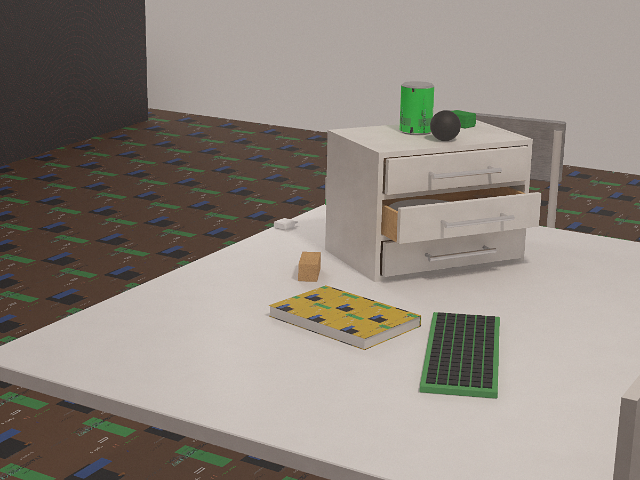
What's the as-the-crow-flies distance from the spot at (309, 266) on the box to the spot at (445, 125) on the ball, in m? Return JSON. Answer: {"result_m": 0.42}
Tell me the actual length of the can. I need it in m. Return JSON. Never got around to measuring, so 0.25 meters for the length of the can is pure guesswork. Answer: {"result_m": 0.12}
